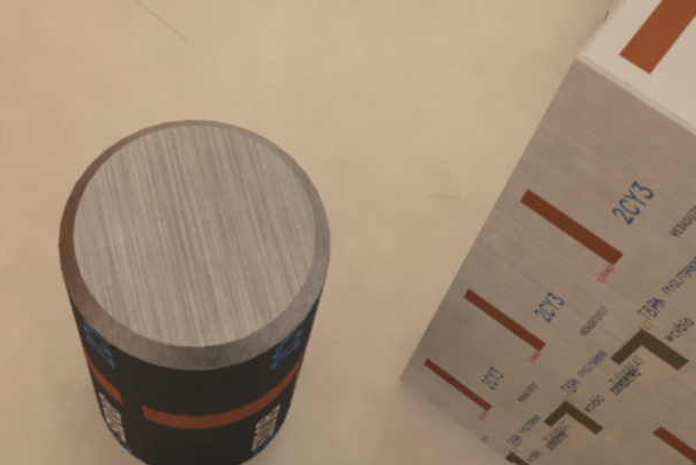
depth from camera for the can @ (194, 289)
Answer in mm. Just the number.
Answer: 273
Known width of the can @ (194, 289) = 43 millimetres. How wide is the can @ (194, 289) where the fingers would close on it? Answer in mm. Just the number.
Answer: 43
